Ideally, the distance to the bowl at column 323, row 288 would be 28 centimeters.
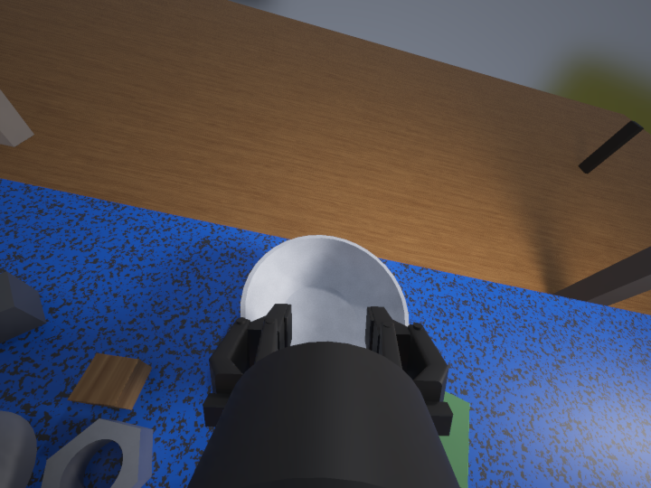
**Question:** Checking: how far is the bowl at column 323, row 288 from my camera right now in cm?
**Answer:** 22.5

